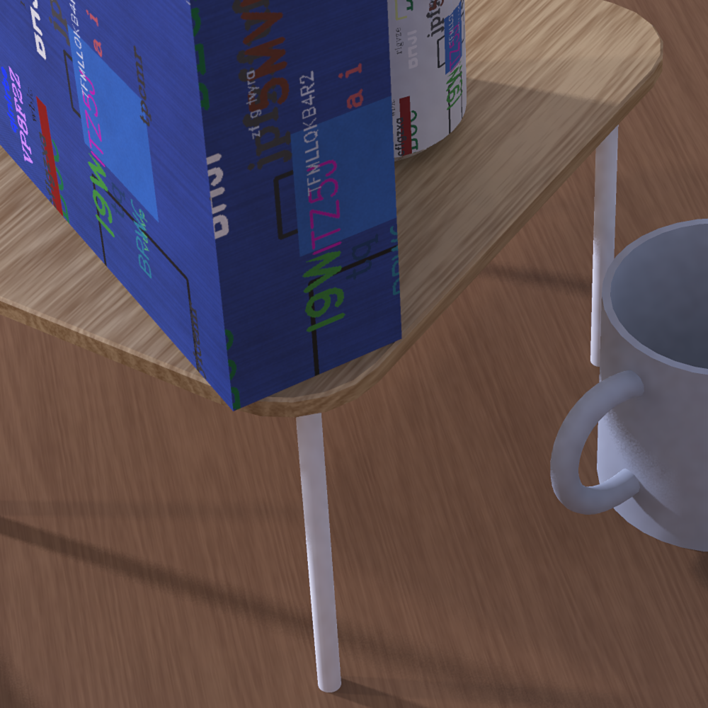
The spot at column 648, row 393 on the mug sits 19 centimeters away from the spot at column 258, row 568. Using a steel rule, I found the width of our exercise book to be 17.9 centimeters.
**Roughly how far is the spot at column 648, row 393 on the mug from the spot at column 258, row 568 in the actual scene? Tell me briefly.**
I get 19 centimeters.

